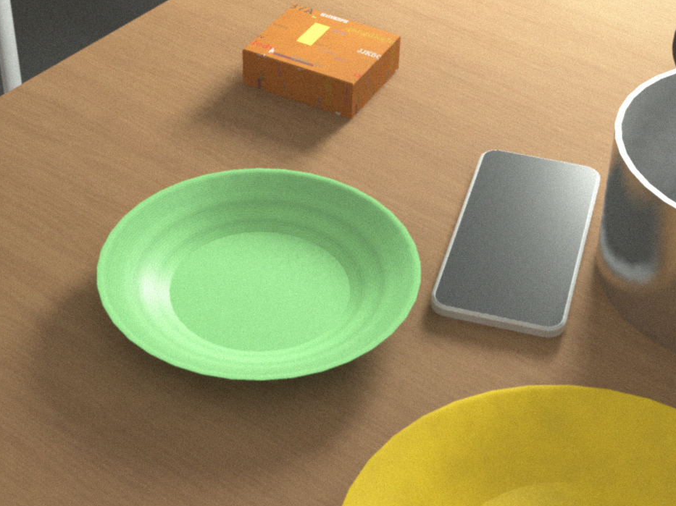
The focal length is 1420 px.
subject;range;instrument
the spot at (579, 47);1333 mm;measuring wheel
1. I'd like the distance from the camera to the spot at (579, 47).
1333 mm from the camera.
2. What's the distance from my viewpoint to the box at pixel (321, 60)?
1236 mm from the camera.
